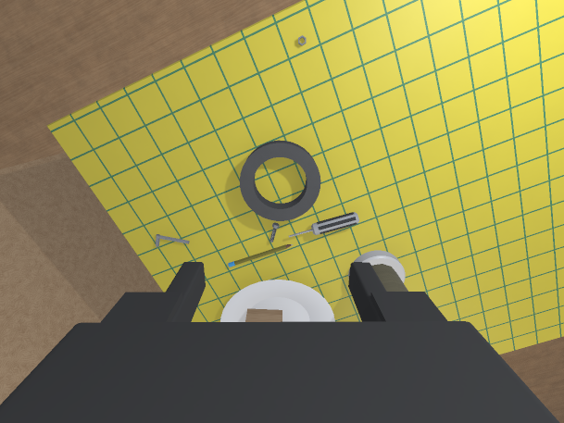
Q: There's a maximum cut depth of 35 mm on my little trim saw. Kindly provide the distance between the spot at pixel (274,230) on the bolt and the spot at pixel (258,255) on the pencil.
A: 52 mm
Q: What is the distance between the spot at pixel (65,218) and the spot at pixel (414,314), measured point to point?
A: 898 mm
